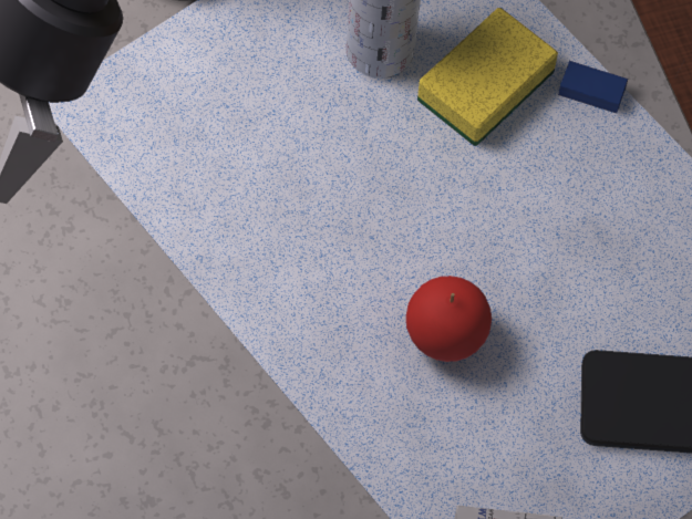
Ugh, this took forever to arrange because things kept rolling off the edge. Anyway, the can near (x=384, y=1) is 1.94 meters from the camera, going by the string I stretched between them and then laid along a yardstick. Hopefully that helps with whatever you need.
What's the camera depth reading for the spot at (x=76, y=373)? 1.92 meters from the camera.
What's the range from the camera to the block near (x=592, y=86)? The camera is 2.03 meters from the block near (x=592, y=86).
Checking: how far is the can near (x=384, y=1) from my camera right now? It's 1.94 meters away.
